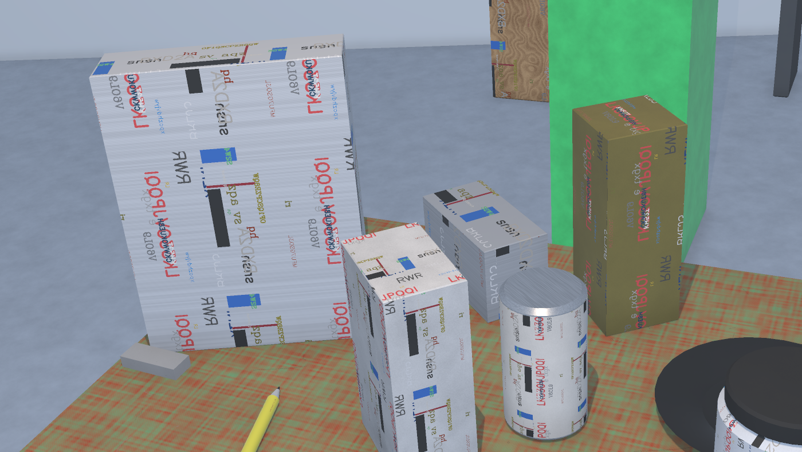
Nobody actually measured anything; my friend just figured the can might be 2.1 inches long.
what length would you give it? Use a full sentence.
Along its longest axis, the can measures 5.2 inches.
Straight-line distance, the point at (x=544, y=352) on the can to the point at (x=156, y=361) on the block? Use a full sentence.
In the real scene, the point at (x=544, y=352) on the can and the point at (x=156, y=361) on the block are separated by 14.2 inches, point to point.
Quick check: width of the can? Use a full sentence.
Edge to edge, the can spans 2.5 inches.
